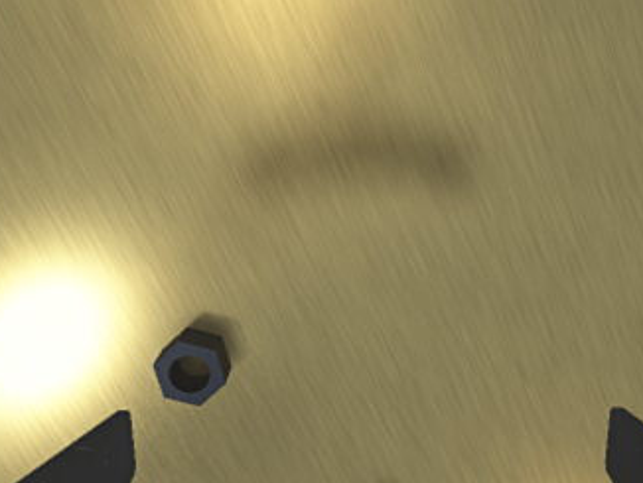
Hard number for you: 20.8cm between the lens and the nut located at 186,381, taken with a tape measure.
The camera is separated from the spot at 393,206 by 19.2cm.
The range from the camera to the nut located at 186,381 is 20.8cm.
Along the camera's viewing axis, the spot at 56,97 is 18.7cm out.
